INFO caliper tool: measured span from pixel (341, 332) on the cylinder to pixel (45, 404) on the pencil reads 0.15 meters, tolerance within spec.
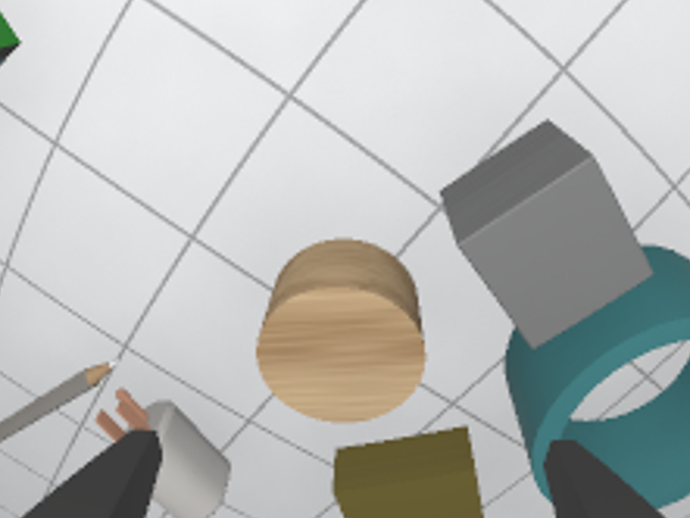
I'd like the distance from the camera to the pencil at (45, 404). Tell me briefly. Depth: 0.219 meters.
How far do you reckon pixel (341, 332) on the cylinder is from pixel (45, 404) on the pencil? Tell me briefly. Straight line: 0.15 meters.
